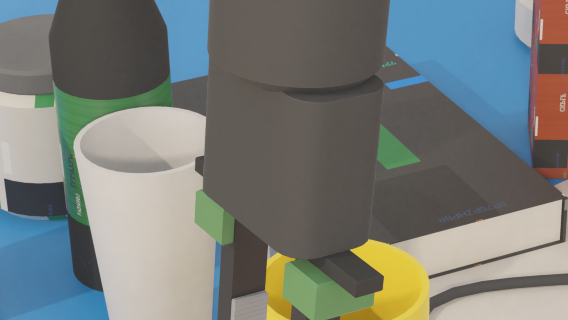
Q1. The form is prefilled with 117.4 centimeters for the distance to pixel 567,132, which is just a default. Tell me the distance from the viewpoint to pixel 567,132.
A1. Its depth is about 96.6 centimeters.

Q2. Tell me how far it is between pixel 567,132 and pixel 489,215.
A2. About 10.3 centimeters.

